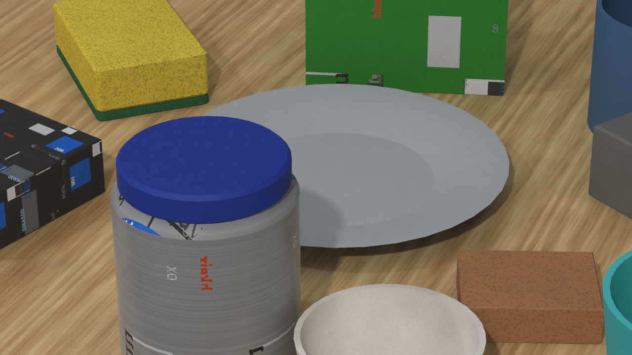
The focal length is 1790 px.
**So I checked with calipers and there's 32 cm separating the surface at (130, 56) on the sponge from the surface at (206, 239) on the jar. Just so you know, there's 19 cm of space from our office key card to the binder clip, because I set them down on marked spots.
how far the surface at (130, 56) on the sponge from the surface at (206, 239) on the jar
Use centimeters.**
32 cm

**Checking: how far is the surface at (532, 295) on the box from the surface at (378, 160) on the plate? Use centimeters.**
19 cm

